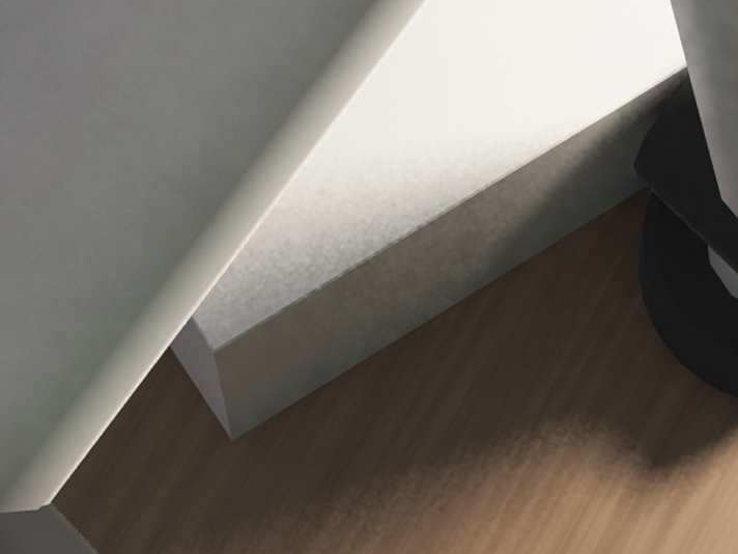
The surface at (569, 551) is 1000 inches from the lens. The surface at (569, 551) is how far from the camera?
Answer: I think there's been a mix-up: it looks like 44.1 inches, not 1000 inches.
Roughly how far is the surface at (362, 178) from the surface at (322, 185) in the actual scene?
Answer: 0.5 inches
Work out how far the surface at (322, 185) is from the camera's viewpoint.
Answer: 42.2 inches
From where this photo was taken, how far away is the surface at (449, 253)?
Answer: 43.5 inches
